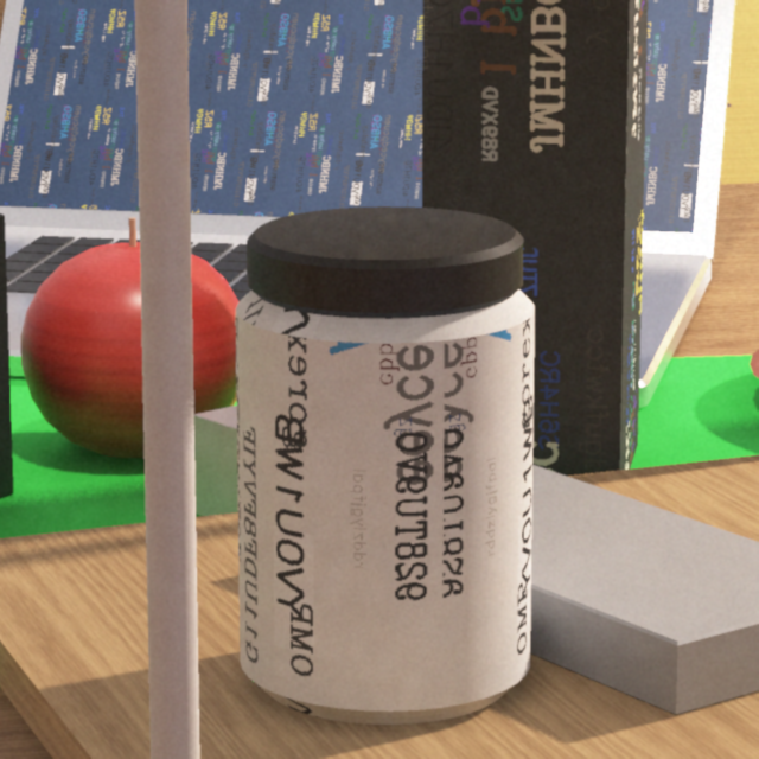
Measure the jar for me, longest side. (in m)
0.137
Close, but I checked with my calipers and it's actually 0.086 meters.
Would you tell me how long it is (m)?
0.086
